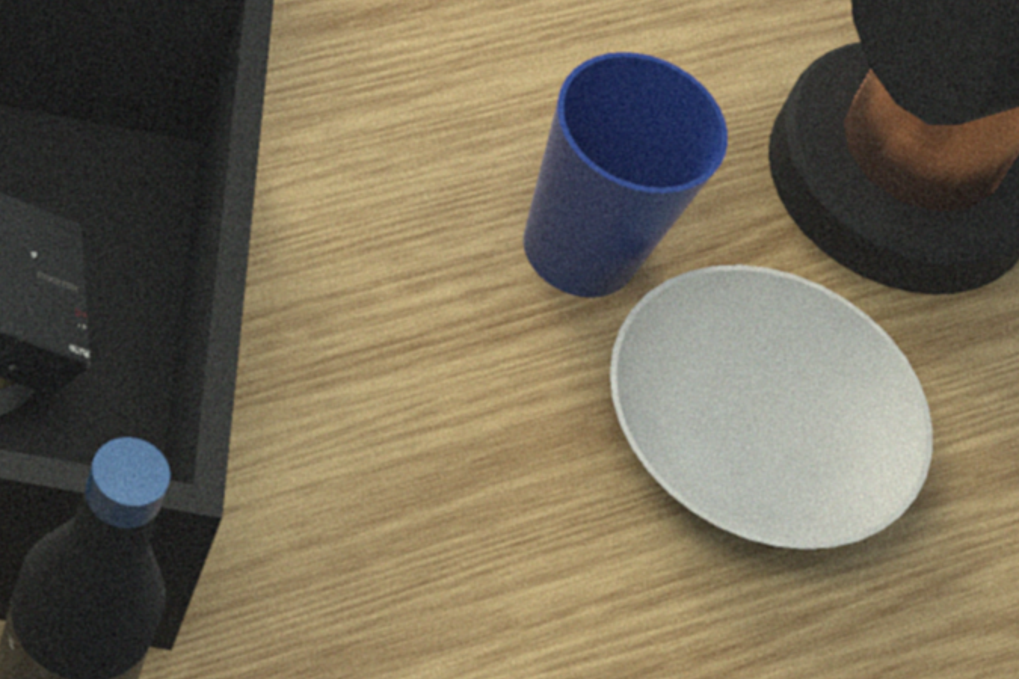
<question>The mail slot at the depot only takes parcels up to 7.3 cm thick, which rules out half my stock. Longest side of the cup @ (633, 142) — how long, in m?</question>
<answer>0.12 meters</answer>
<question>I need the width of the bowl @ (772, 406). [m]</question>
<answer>0.16 meters</answer>
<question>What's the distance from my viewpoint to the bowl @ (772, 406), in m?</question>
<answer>1.57 meters</answer>
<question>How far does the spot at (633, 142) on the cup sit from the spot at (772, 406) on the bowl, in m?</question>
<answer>0.15 meters</answer>
